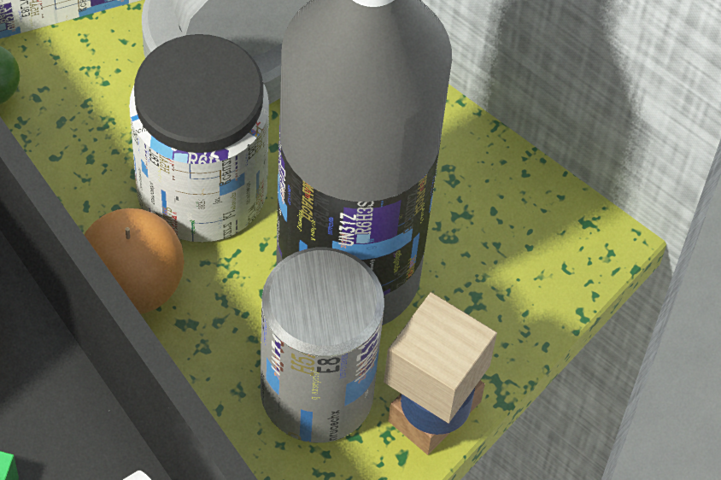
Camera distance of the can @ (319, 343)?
45.9 in
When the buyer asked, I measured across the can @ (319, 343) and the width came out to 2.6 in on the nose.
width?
2.6 in
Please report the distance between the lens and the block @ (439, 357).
48.5 in
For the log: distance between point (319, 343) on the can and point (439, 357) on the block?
2.9 in
